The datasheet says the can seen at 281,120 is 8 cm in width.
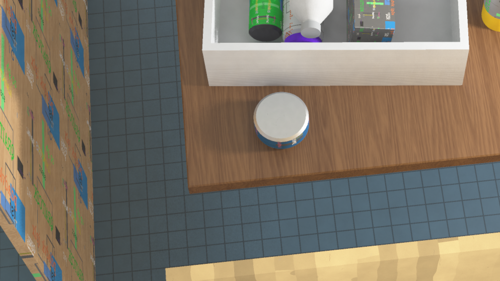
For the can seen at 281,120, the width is 8 cm.
